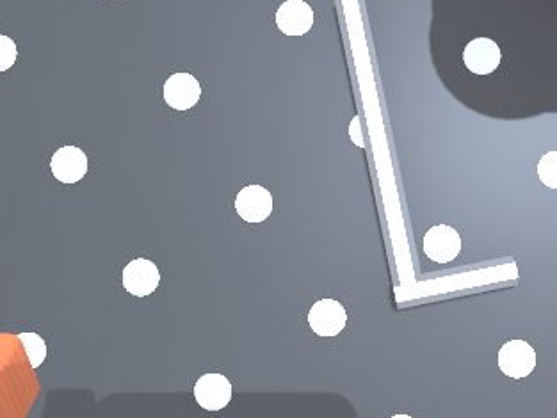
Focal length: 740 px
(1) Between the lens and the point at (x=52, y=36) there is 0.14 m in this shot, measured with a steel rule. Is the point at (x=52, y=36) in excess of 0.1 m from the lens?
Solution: yes
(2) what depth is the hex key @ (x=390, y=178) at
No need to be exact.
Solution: 0.12 m
